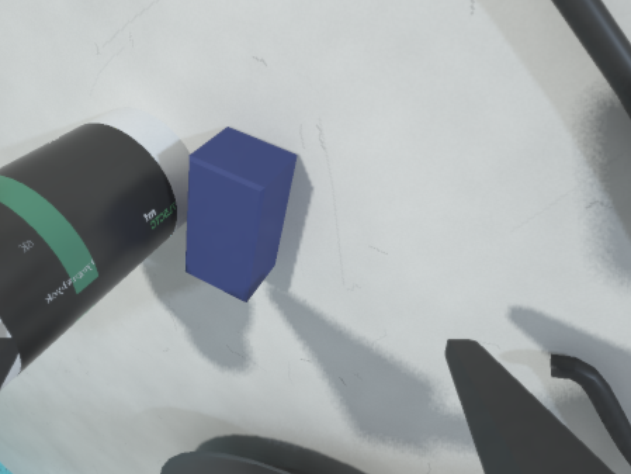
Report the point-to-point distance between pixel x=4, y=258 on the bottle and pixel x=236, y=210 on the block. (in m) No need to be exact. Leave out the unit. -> 0.06
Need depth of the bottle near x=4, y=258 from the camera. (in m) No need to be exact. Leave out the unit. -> 0.12
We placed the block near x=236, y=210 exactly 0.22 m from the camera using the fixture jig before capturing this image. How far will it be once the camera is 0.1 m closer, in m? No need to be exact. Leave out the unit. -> 0.12
